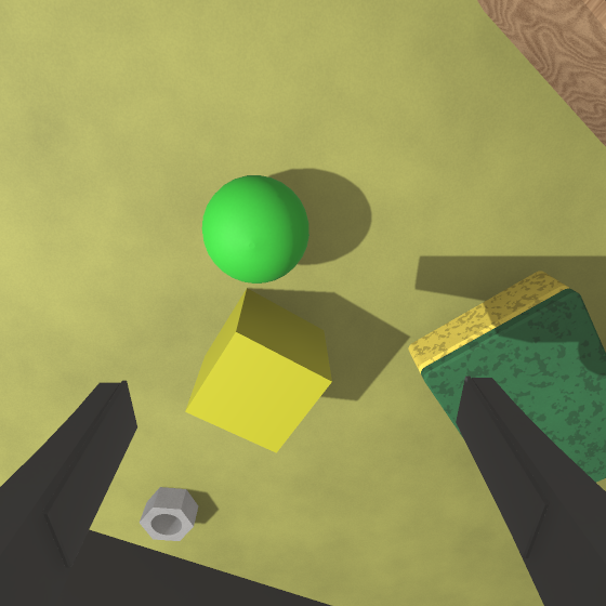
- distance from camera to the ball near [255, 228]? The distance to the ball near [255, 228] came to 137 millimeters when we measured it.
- 137 millimeters
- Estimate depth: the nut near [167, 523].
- 240 millimeters
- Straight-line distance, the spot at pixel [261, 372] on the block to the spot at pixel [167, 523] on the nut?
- 144 millimeters
